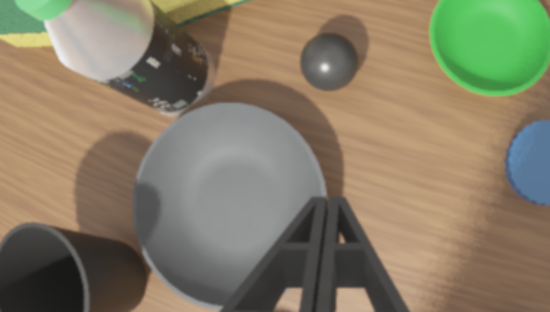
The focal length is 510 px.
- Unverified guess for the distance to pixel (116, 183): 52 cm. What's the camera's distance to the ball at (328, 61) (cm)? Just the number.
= 31.7
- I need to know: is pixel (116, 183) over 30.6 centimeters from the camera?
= Yes.
